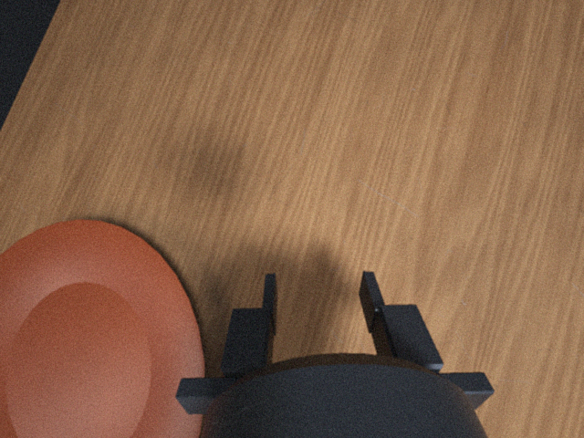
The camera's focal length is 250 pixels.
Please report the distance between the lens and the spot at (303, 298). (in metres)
0.177

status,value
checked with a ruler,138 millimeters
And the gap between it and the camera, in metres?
0.138

